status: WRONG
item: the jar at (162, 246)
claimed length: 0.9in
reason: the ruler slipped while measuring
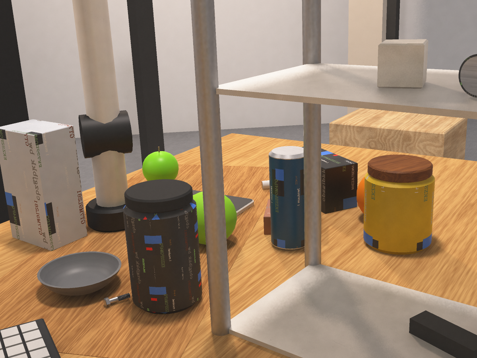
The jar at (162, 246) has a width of 3.1in.
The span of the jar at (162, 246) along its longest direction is 5.8in.
